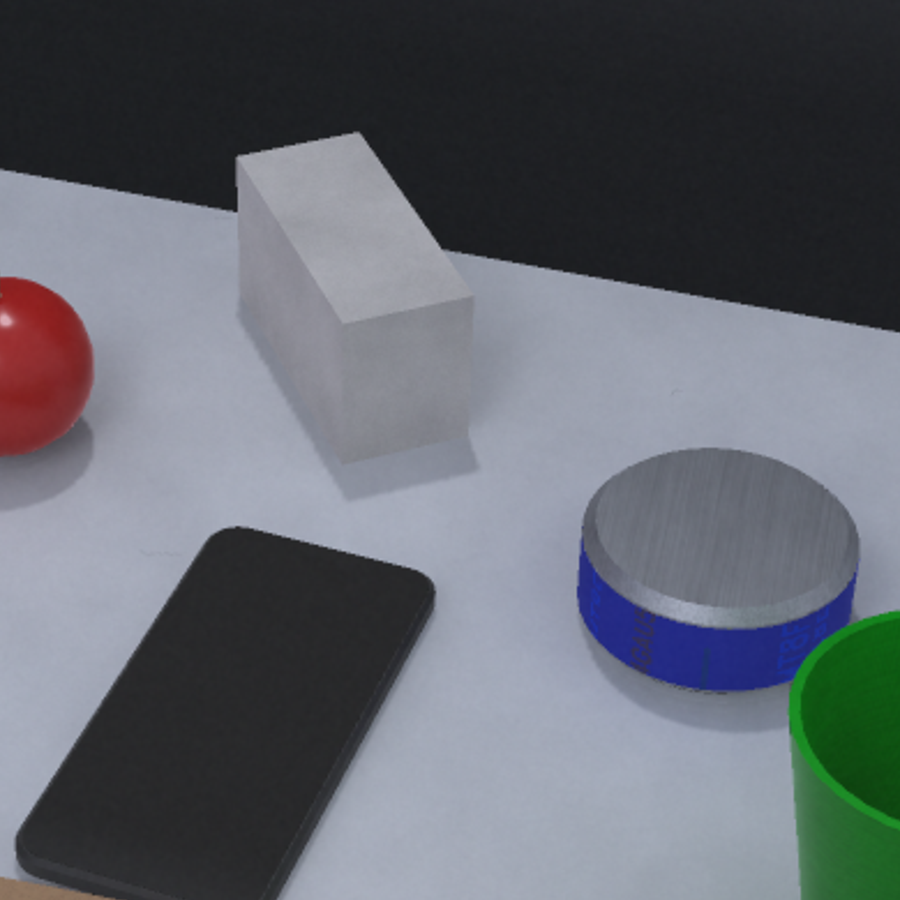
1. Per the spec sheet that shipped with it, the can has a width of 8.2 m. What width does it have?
8.2 m can't be right. It looks like about 8.2 cm.
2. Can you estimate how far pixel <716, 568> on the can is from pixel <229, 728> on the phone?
15.5 cm
